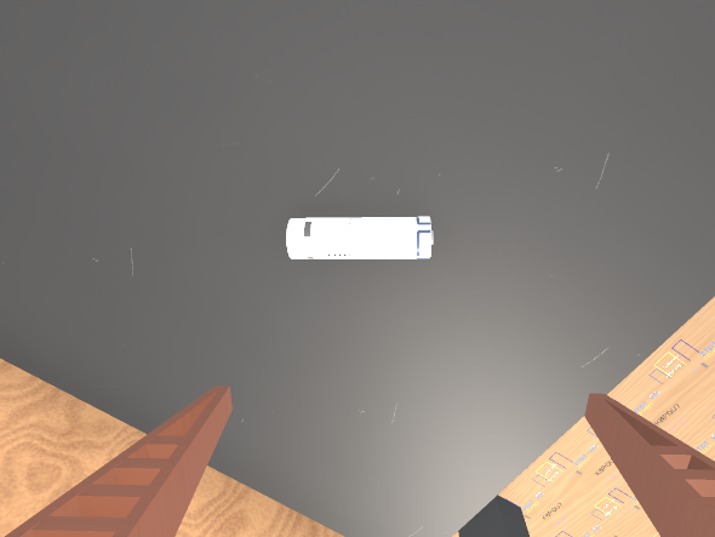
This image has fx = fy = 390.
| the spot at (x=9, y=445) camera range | 22.8 centimeters |
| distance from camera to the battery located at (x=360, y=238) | 18.7 centimeters |
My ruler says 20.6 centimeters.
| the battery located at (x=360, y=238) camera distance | 20.6 centimeters |
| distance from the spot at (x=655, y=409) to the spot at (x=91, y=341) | 141.1 centimeters |
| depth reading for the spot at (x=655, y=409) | 113.8 centimeters |
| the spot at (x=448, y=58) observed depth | 19.1 centimeters |
